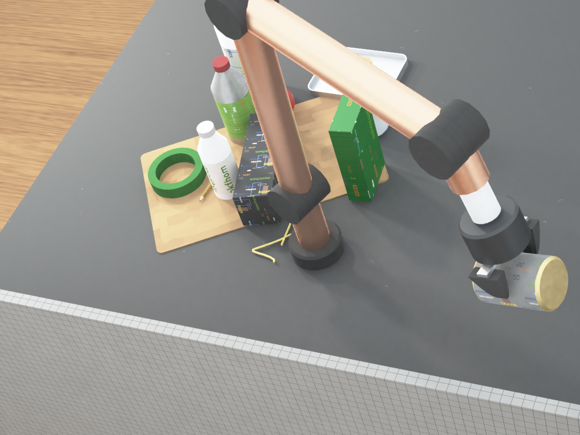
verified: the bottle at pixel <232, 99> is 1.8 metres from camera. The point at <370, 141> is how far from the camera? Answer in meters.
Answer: Depth: 1.7 metres.
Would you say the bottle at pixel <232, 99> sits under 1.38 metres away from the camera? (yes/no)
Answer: no
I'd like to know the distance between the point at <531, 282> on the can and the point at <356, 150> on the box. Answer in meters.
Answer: Straight line: 0.41 metres.
